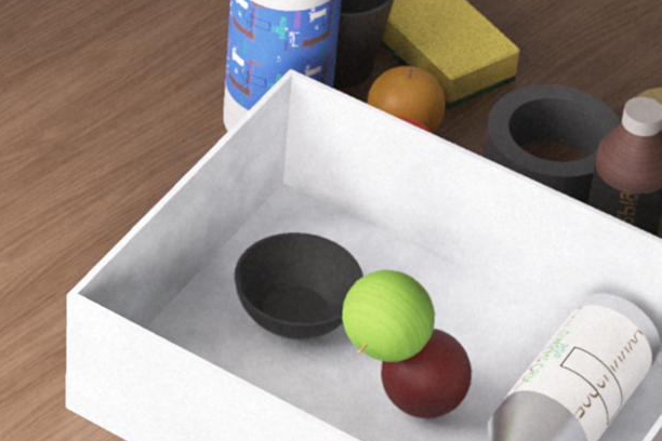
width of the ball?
about 0.2ft

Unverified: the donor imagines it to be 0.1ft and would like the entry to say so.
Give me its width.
about 0.2ft

